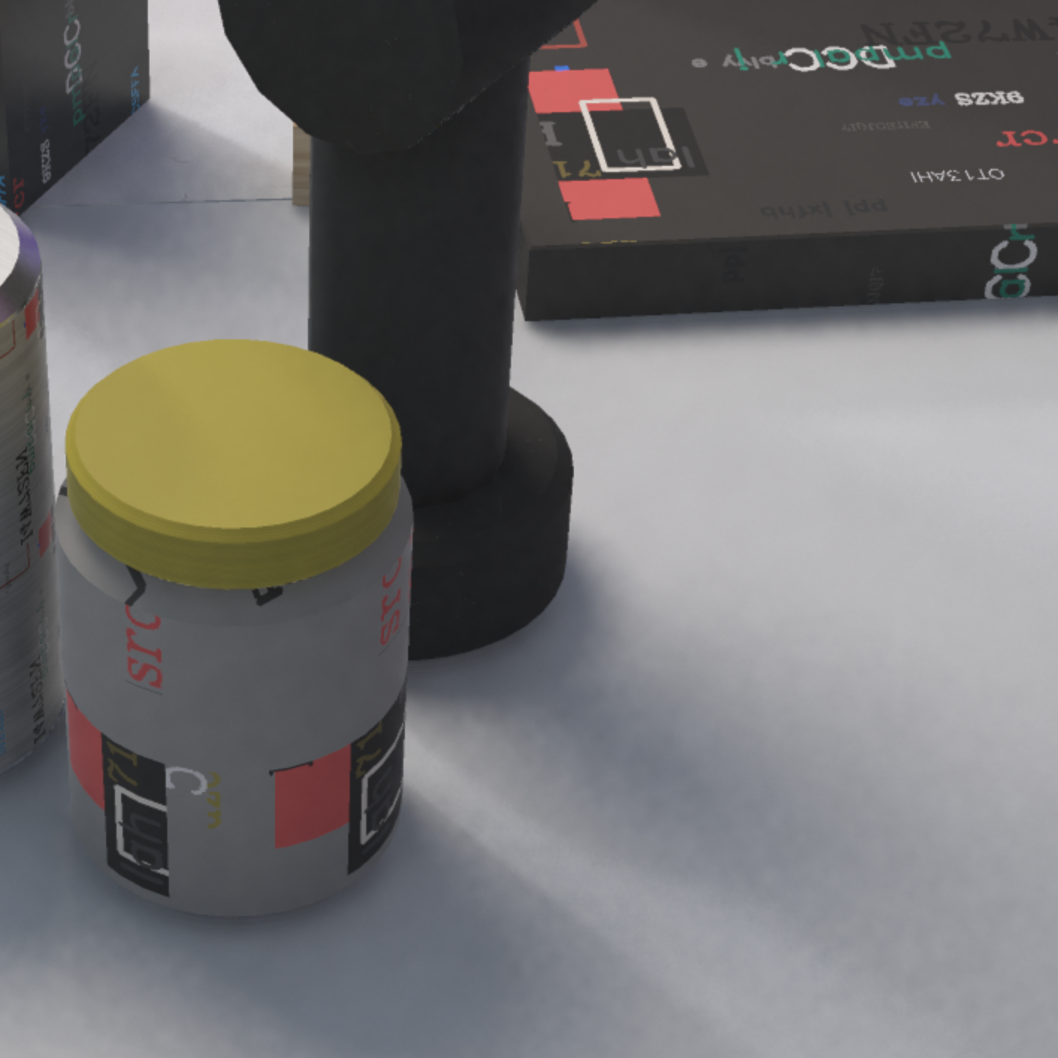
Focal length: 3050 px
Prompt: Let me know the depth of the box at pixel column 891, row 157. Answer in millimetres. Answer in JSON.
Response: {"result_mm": 835}

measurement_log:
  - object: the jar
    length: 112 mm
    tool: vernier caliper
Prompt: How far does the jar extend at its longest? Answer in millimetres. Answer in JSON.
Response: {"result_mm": 112}

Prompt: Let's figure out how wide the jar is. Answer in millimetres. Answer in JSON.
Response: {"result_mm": 65}

